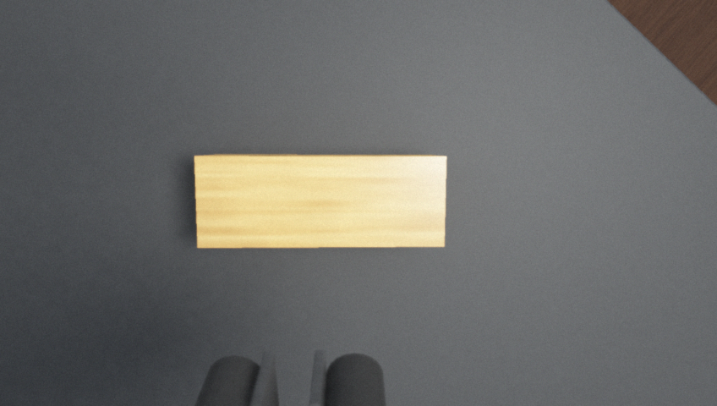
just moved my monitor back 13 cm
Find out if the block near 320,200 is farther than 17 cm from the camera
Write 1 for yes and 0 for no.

1

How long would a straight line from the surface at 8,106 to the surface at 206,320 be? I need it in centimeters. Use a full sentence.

The distance from the surface at 8,106 to the surface at 206,320 is 14 cm.

